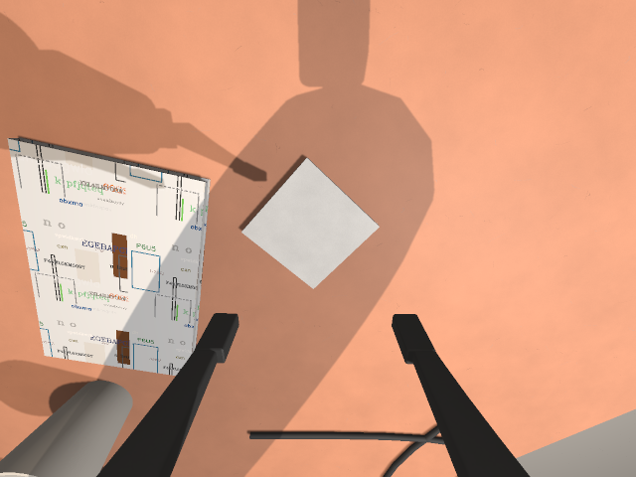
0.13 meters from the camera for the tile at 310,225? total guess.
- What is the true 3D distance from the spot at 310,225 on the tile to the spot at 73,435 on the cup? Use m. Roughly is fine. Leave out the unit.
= 0.27
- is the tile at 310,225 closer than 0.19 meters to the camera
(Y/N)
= N
